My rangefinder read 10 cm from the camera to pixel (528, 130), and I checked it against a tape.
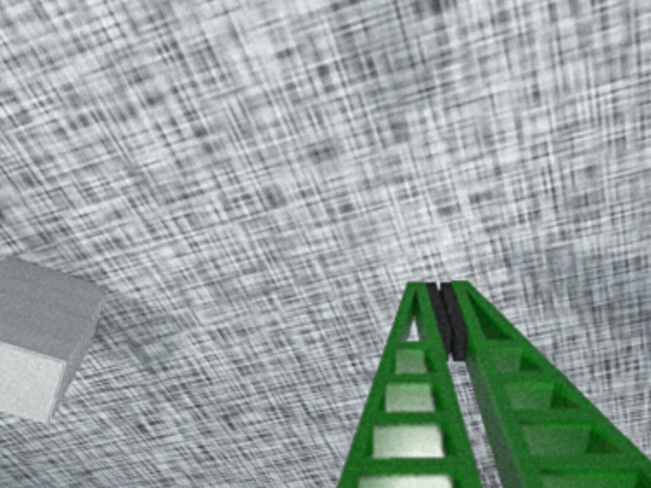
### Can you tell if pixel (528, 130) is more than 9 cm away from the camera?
Yes

